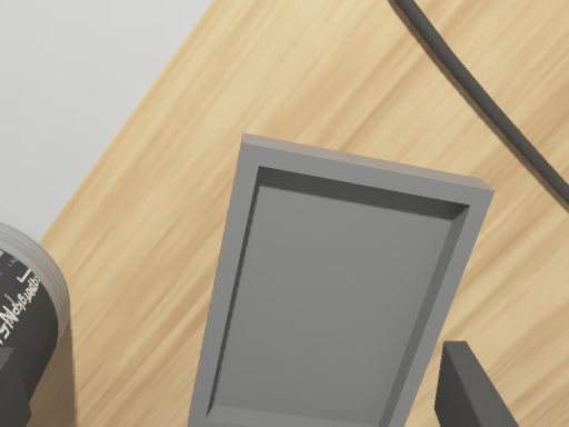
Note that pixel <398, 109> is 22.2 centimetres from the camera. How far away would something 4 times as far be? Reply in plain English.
It works out to 88.8 centimetres.
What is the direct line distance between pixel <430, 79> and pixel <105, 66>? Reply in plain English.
Going straight from pixel <430, 79> to pixel <105, 66> covers 12.3 centimetres.
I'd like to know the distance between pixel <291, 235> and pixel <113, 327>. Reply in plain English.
The vector from pixel <291, 235> to pixel <113, 327> has a length of 9.1 centimetres.
